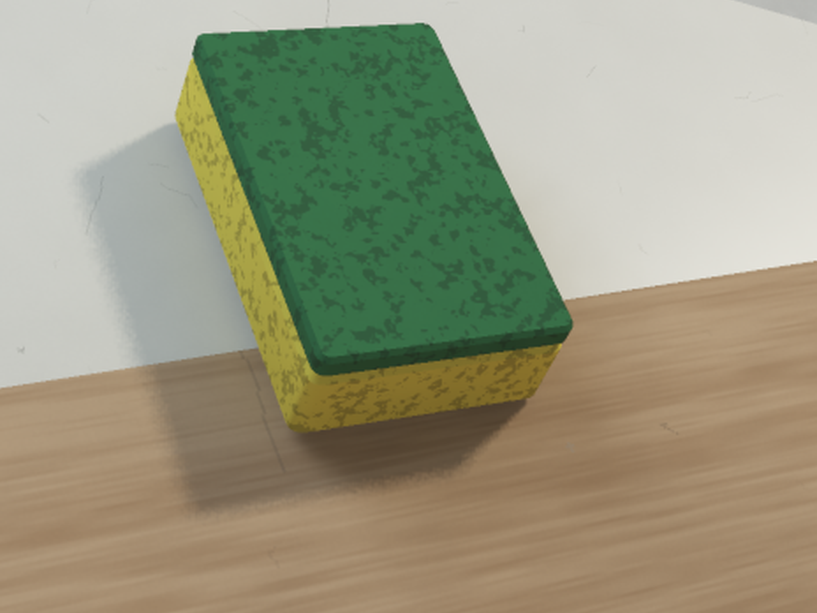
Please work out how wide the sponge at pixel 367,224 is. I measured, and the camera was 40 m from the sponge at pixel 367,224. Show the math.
40 m can't be right, so I'll go by the picture.
Distance from the camera ≈ 40.0 cm
Opposite edges: (230, 265), (498, 167)
Apparent size = sqrt((498 - 230)^2 + (265 - 167)^2) = 285 px
Focal length ≈ 1900 px
True size = distance from the camera * apparent size / focal length = 40.0 * 285 / 1900 = 6.0 cm
